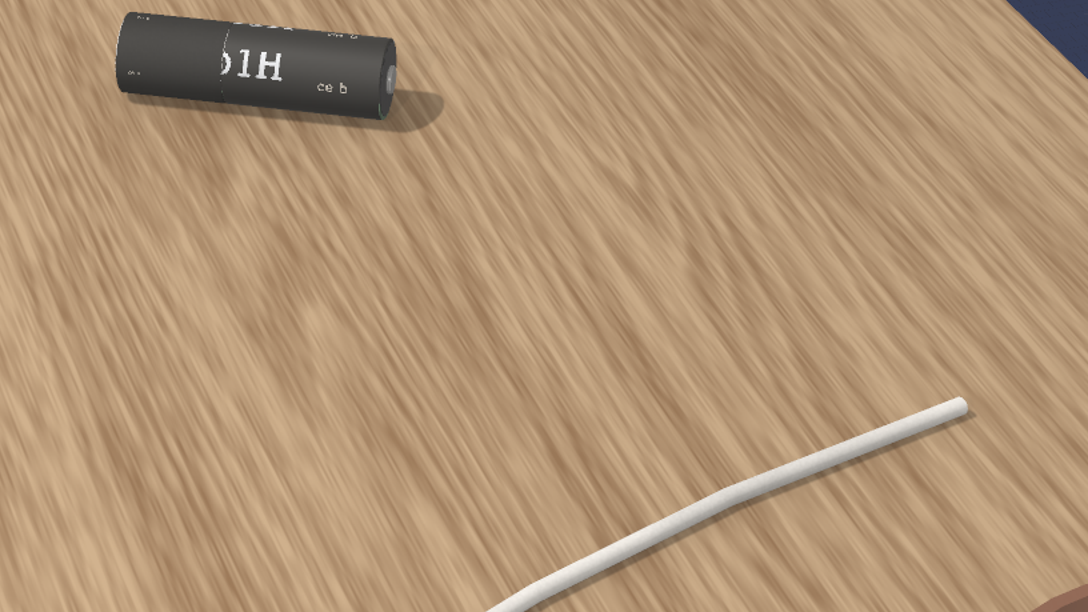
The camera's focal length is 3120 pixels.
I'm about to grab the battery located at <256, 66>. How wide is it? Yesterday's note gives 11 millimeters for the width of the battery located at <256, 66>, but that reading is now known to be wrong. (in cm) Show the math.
Distance ≈ 79.9 cm
Edge pixels: (251, 105), (260, 25)
Size in pixels = √((260 - 251)² + (105 - 25)²) = 81 px
True size = distance · size in pixels / focal length = 79.9 · 81 / 3120 = 2.1 cm
